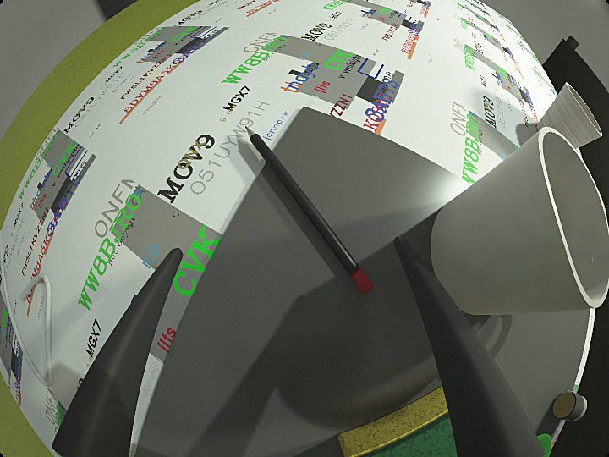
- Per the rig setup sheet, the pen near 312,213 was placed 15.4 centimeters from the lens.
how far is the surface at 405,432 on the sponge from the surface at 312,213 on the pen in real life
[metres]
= 0.155
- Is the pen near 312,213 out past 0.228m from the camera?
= no
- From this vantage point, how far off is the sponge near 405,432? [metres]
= 0.093
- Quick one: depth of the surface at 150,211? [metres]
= 0.162
